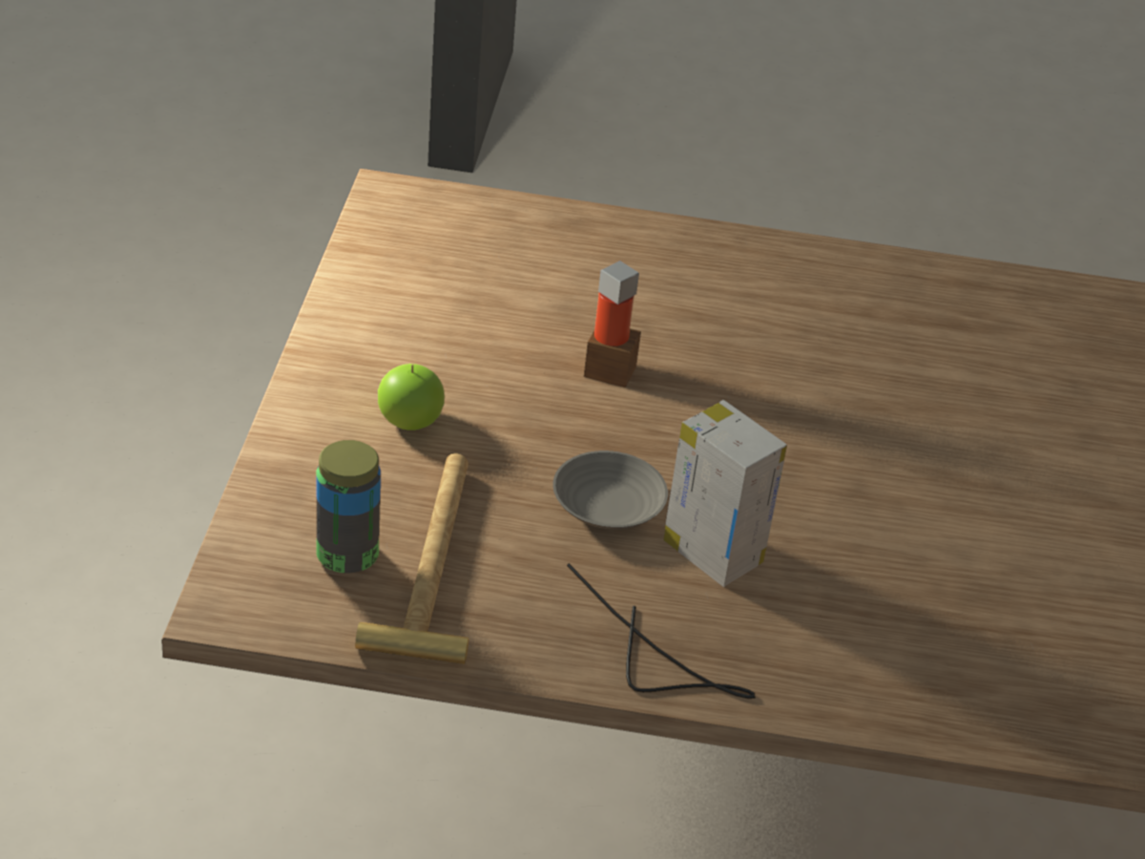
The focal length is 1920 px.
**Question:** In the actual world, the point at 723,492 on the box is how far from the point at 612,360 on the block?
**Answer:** 0.35 m

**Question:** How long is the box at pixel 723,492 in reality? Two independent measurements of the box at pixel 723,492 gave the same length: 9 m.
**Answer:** It looks closer to 0.18 m, so I'd double-check that 9 m.

